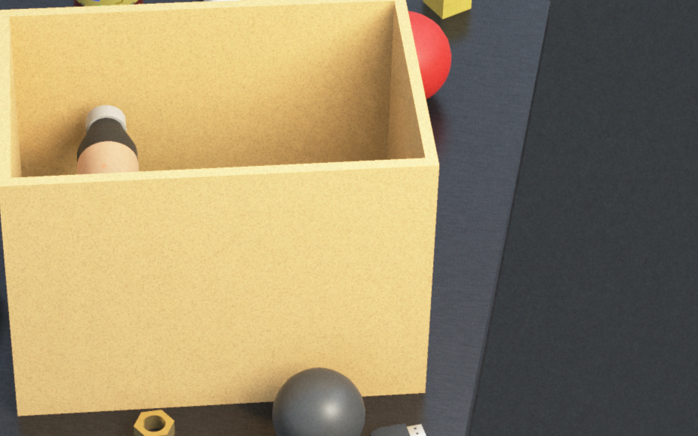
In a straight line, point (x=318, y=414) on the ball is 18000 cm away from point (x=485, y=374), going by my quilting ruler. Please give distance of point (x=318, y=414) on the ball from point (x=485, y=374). I think there's been a mix-up: it looks like 129 cm, not 18000 cm.
